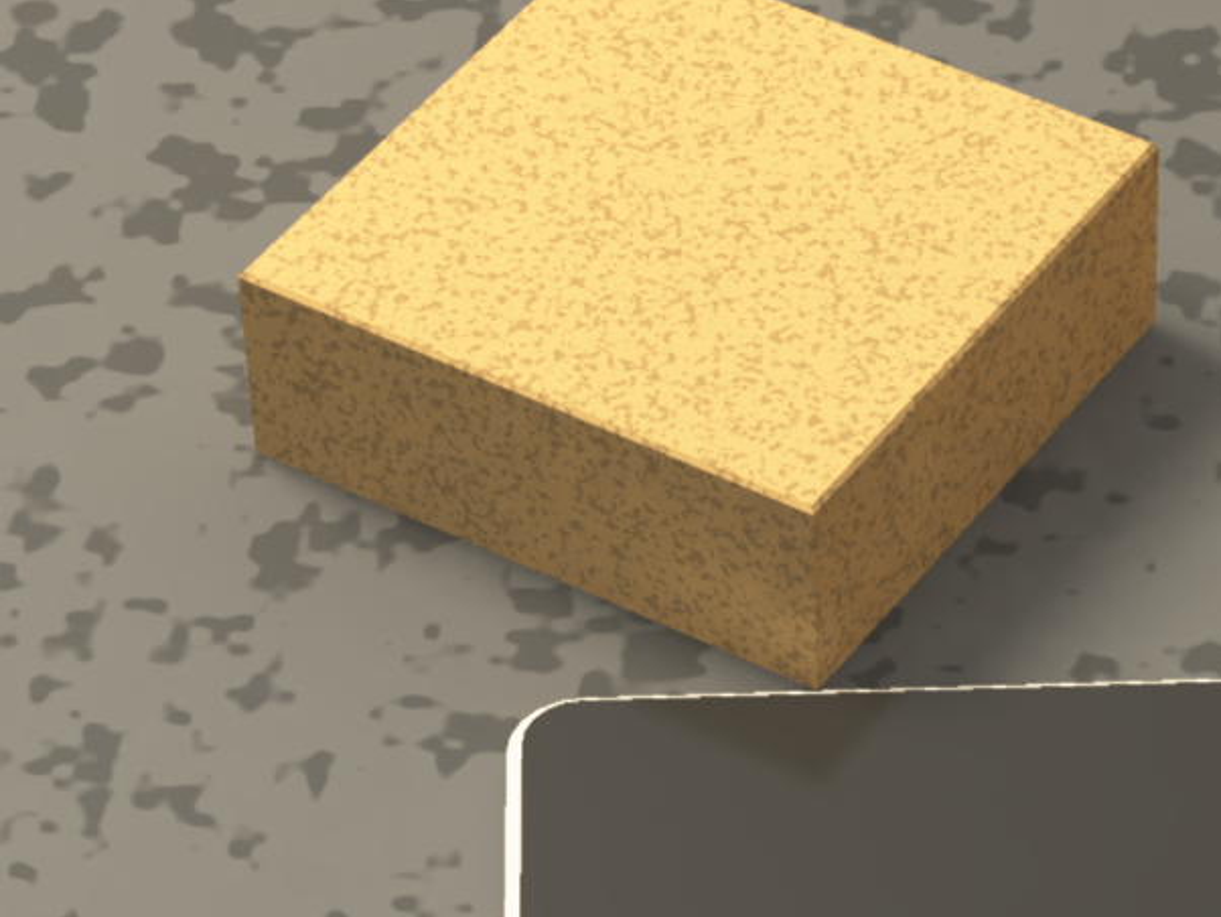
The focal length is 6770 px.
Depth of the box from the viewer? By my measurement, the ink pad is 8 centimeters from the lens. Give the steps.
Actual size ≈ 10.8 cm
Opposite edges: (367, 154), (1043, 441)
Size in the image = √((1043 − 367)² + (441 − 154)²) = 734 px
Distance = focal length × actual size ÷ size in the image = 6770 × 10.8 ÷ 734 = 99.6 cm
